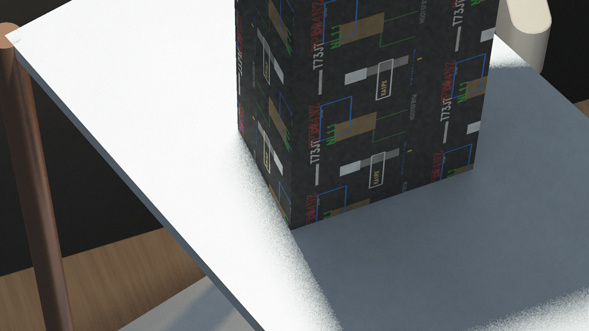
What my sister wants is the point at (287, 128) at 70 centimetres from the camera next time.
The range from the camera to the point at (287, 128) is 67 centimetres.
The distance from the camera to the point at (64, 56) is 78 centimetres.
